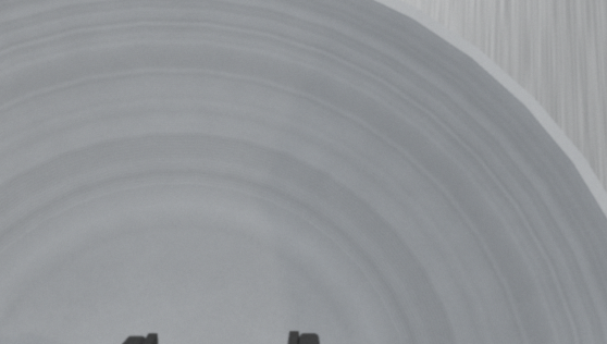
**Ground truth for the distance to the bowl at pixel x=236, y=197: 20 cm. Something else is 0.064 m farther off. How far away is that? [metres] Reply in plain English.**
That would be 0.264 m.

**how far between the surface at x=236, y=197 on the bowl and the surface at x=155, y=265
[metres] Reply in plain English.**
0.025 m

